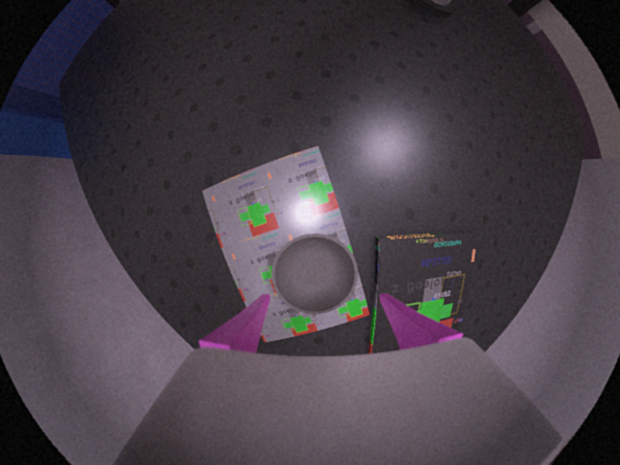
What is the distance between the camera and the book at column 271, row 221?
204 millimetres
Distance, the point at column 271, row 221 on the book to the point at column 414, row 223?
155 millimetres
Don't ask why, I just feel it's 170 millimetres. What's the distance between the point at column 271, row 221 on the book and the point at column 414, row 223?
155 millimetres
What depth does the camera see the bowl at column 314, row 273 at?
208 millimetres
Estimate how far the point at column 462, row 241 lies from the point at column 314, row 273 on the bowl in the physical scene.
183 millimetres
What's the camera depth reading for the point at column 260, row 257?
210 millimetres
